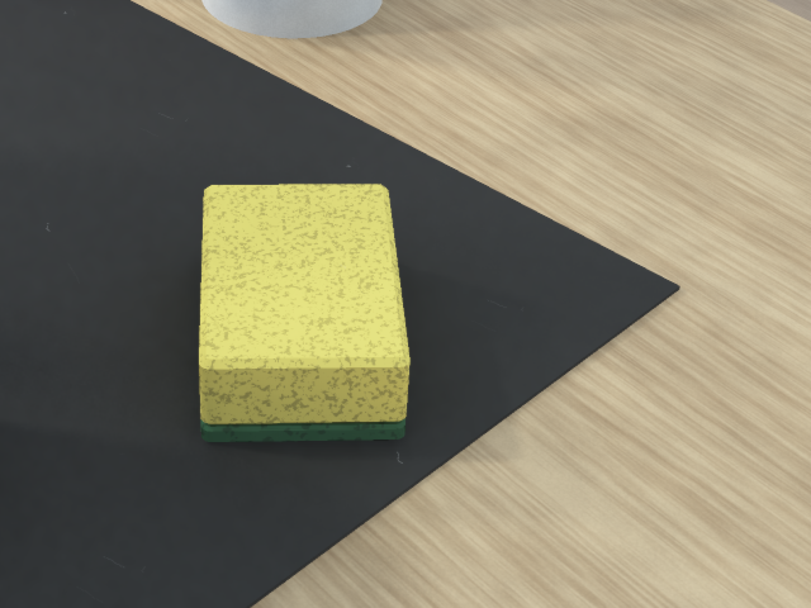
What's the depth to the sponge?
47.1 centimeters

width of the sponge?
5.8 centimeters

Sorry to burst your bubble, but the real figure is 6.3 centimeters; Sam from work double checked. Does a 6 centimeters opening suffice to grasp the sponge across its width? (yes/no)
No

